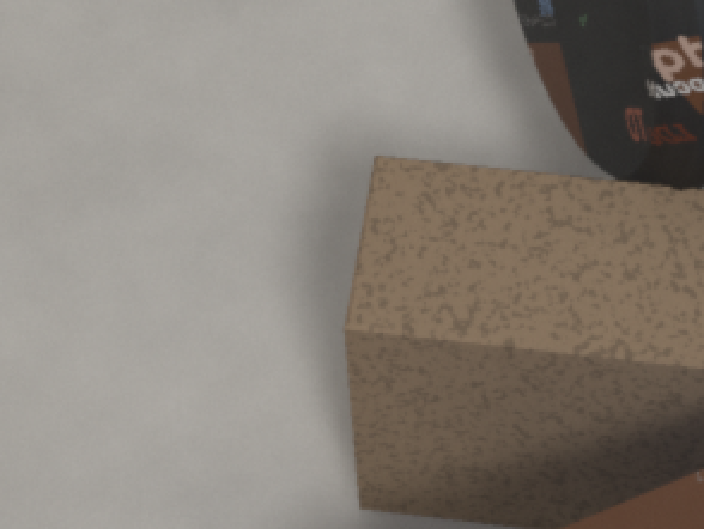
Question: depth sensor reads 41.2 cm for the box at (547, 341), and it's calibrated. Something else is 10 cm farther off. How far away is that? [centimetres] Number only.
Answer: 51.2

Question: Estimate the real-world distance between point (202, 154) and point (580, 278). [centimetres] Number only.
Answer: 15.1

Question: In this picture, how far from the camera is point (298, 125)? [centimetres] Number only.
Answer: 54.4

